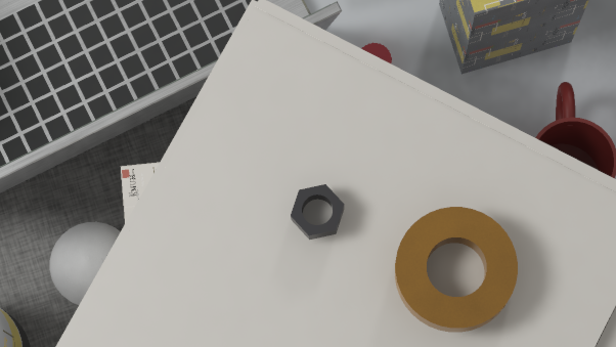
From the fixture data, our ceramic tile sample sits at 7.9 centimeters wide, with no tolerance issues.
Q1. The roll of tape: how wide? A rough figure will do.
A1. About 6 centimeters.

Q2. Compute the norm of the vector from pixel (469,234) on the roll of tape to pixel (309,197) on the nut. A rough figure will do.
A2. About 9 centimeters.

